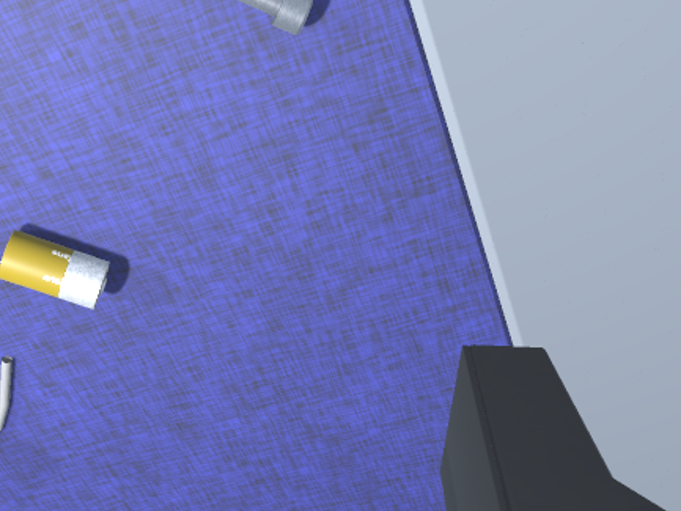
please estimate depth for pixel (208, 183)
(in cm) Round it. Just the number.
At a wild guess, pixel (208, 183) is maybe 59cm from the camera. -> 43
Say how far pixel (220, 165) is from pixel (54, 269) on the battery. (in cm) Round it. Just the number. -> 10
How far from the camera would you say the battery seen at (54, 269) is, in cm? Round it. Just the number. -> 43
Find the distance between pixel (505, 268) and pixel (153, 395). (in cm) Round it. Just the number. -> 90
